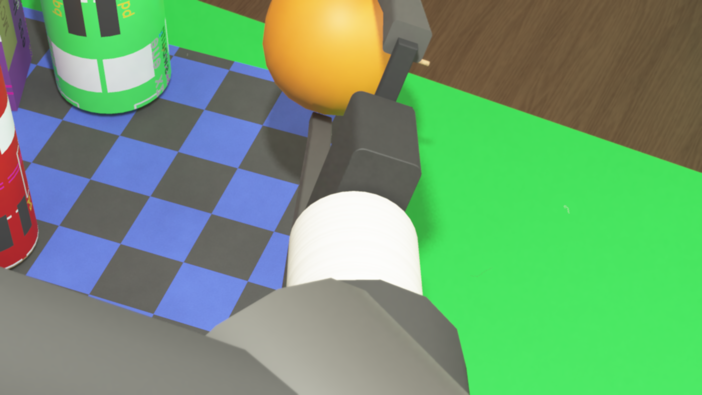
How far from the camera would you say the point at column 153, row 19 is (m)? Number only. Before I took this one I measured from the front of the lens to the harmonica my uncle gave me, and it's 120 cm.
0.799

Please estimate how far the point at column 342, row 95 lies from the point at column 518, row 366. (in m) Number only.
0.173

